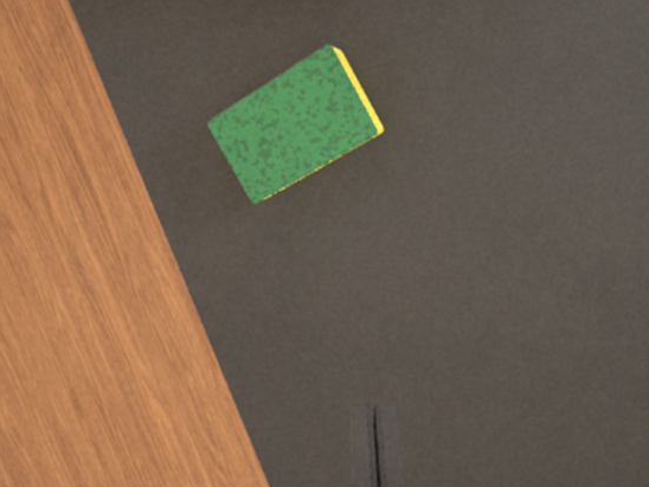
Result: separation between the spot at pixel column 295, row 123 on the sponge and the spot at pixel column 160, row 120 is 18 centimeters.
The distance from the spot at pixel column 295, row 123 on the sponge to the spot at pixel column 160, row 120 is 18 centimeters.
